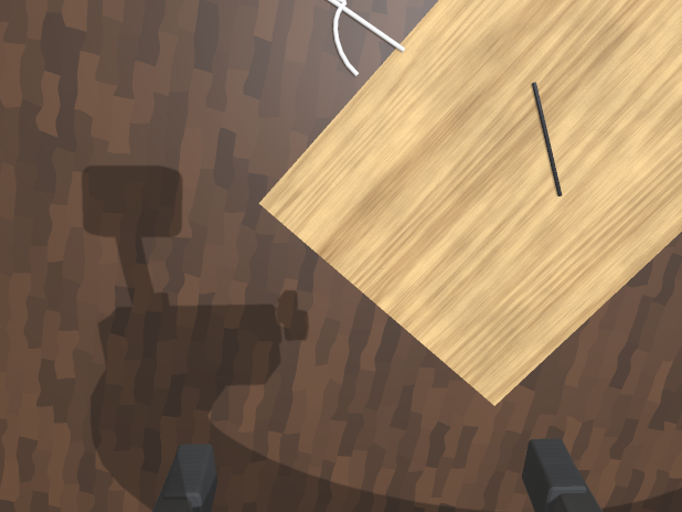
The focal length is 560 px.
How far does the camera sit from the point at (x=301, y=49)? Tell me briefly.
Close to 36.2cm.

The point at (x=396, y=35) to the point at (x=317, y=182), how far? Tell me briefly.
My estimate is 10.8cm.

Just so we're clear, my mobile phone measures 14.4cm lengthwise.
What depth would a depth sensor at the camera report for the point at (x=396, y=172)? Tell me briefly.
Depth: 38.7cm.

